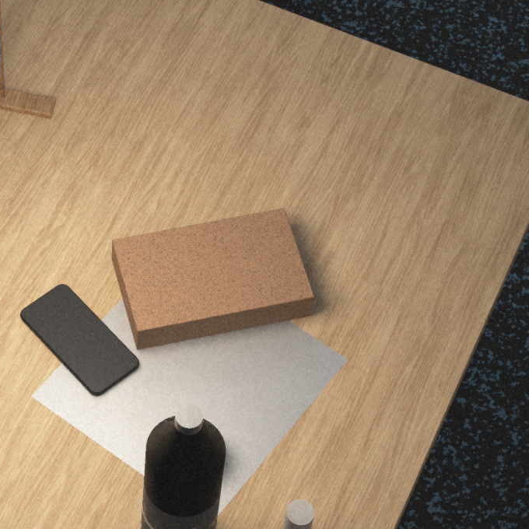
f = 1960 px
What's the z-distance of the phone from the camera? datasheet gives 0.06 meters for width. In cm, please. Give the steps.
Real size ≈ 6.0 cm (as stated)
Edge pixels: (58, 358), (100, 319)
Size in pixels = √((100 − 58)² + (358 − 319)²) = 57 px
Distance = focal length × real size / size in pixels = 1960 × 6.0 / 57 = 206.3 cm
